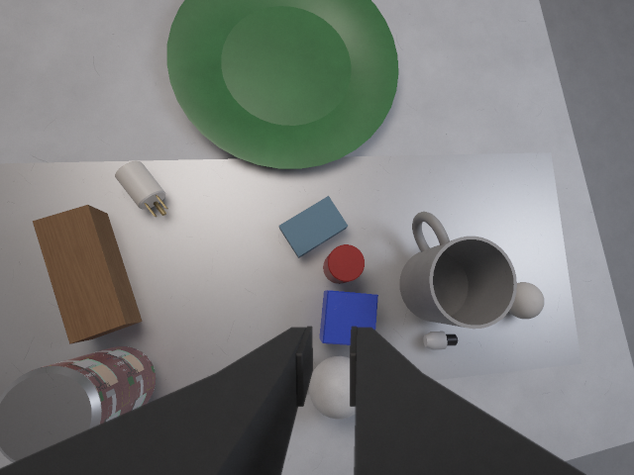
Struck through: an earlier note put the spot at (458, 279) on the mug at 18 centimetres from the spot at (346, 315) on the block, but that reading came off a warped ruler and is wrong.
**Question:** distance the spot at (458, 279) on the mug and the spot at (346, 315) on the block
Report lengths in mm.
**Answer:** 142 millimeters.

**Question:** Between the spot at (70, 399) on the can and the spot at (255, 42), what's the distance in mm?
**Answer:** 381 millimeters.

